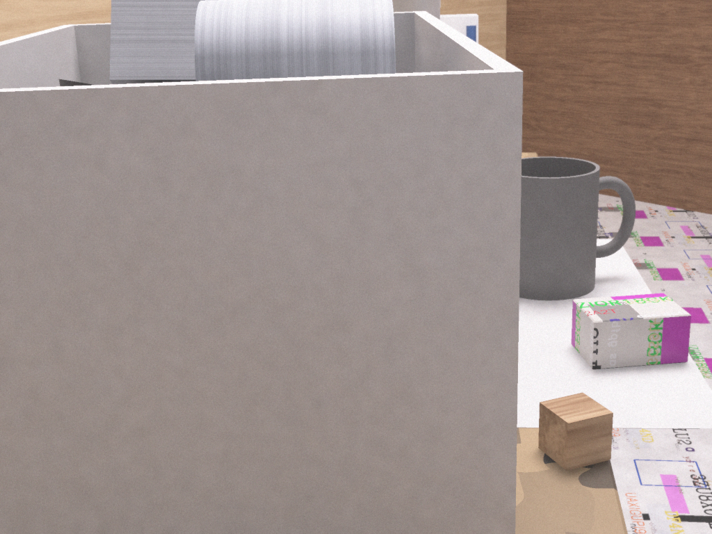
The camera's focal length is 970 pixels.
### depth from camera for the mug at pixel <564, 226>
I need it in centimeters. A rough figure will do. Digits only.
73

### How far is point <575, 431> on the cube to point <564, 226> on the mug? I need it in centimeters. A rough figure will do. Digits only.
26

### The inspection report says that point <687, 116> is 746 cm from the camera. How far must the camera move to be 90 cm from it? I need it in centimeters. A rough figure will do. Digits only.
656

